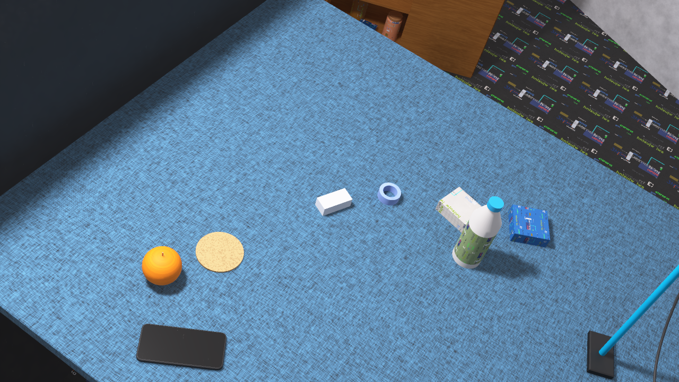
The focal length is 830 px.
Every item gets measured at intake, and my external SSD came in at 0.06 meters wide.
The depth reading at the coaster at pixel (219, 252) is 1.62 meters.
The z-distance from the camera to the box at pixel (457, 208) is 1.77 meters.
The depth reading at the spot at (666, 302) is 1.76 meters.
